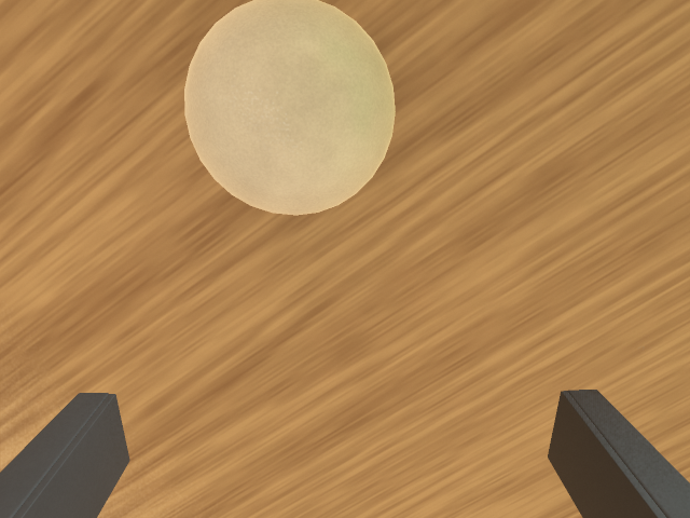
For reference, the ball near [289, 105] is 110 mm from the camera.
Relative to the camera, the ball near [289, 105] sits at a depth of 110 mm.
